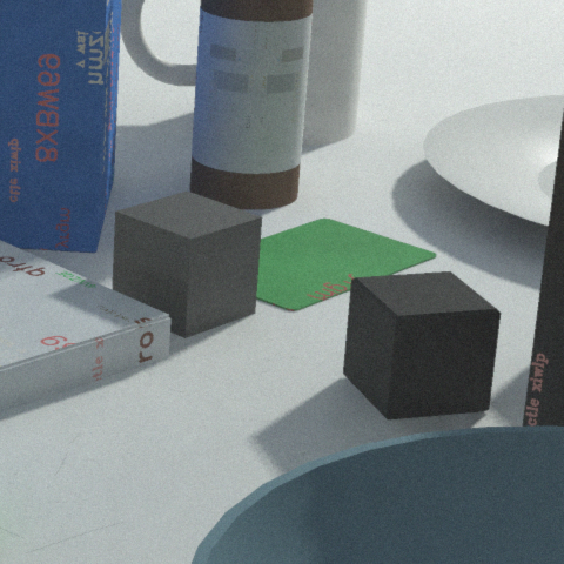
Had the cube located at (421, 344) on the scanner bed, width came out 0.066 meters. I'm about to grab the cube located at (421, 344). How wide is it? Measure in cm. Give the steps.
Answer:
Real size = 6.6 cm (your figure)
Answer: 6.6 cm
